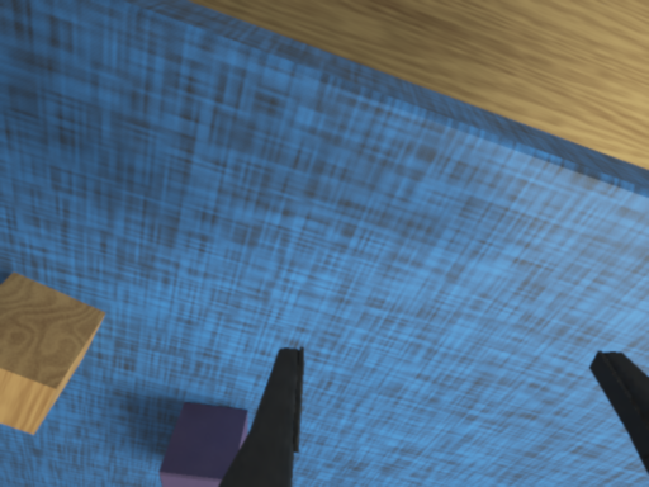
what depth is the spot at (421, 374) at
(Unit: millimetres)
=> 201 millimetres.
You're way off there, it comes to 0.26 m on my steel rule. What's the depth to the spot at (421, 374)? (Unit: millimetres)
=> 260 millimetres.
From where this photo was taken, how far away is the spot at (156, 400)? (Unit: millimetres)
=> 293 millimetres.
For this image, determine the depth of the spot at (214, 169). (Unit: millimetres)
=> 187 millimetres.
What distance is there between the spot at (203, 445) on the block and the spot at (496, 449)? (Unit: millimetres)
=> 199 millimetres.
